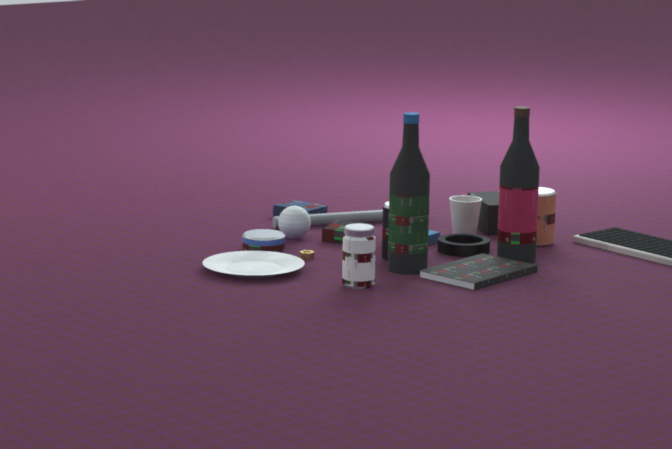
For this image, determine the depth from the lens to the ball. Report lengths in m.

3.67 meters.

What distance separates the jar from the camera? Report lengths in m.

3.3 meters.

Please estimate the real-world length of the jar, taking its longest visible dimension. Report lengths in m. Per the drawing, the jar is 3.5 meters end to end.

Roughly 0.12 meters. The 3.5 meters figure must have the wrong number or unit.

